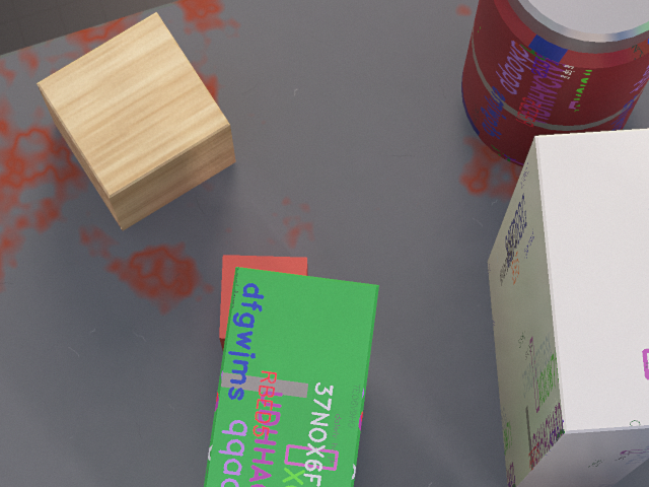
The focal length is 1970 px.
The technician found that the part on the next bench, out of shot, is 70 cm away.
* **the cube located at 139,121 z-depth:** 71 cm
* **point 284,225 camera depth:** 76 cm
